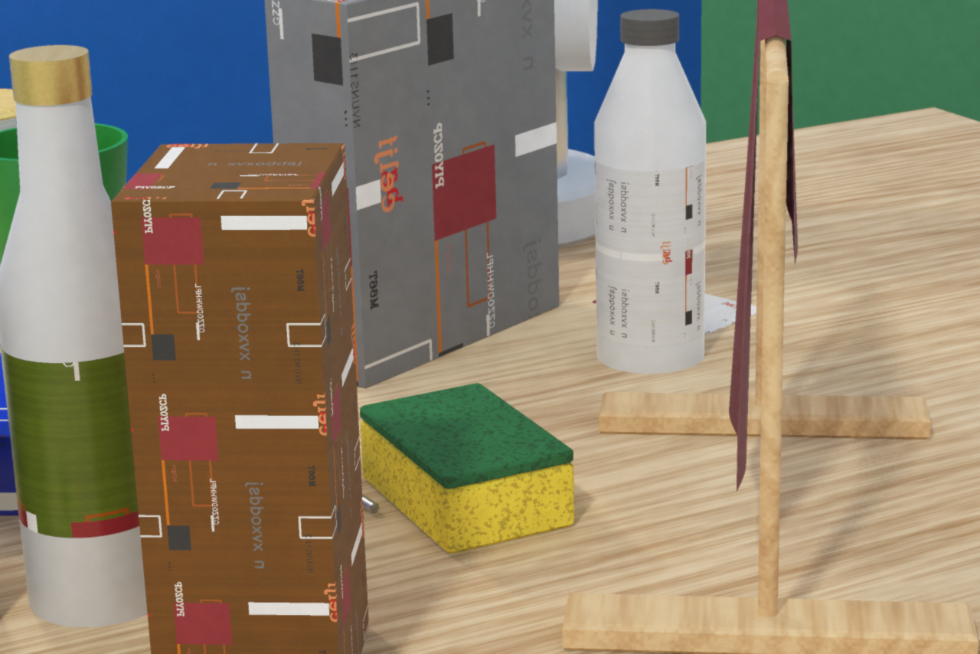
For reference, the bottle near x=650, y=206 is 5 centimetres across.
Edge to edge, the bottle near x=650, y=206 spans 5 centimetres.
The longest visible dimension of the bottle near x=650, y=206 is 17 centimetres.
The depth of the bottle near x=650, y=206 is 96 centimetres.
